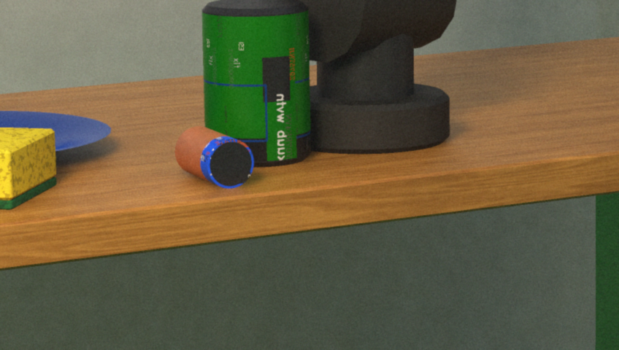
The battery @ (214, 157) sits 1.7 m from the camera.
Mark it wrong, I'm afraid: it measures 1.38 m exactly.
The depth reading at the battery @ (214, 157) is 1.38 m.
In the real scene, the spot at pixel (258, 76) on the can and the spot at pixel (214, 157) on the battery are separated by 0.07 m, point to point.
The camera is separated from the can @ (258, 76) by 1.44 m.
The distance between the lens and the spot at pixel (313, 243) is 2.05 m.
